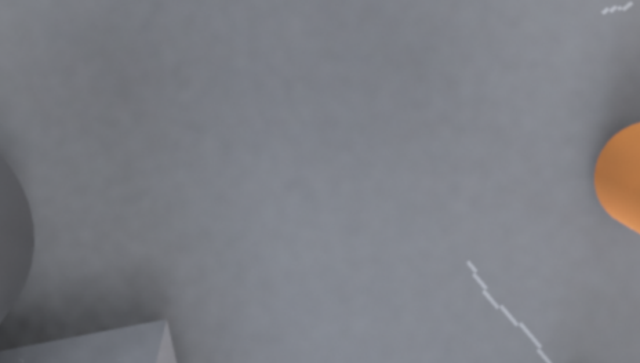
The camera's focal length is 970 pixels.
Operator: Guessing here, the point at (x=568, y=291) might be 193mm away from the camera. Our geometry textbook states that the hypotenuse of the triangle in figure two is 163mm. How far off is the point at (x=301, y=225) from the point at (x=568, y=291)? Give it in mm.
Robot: 60 mm.
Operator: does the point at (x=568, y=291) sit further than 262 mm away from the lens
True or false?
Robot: False.
